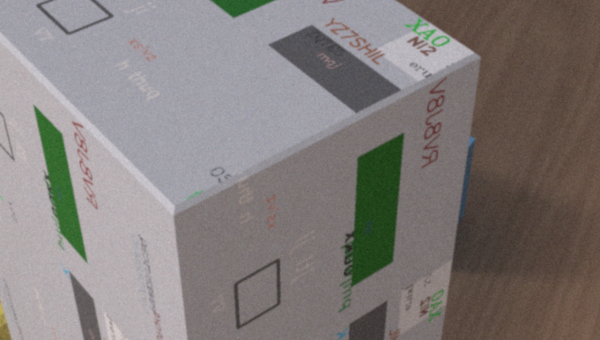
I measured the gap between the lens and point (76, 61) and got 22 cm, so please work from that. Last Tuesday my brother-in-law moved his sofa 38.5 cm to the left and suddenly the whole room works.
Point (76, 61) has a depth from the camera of 22 cm.
